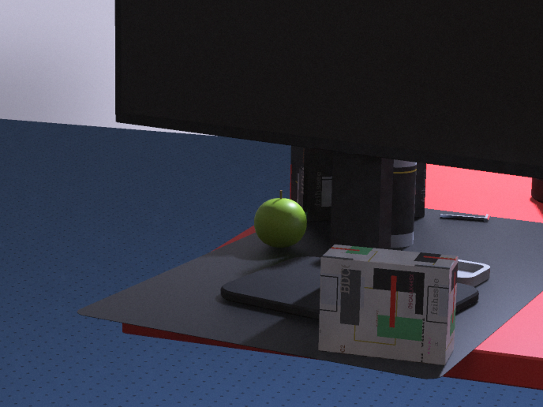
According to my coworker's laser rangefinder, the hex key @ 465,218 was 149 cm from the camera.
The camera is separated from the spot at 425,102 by 112 cm.
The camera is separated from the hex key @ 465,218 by 149 cm.
